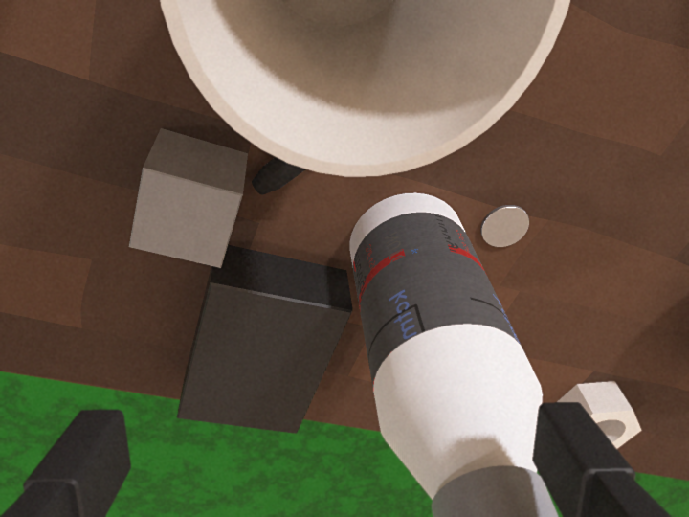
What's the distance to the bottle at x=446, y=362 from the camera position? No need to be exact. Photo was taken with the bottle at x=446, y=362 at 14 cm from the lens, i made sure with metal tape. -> 14 cm
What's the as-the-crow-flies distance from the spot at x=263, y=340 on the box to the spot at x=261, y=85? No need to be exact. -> 12 cm
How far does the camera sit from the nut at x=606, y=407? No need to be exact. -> 28 cm
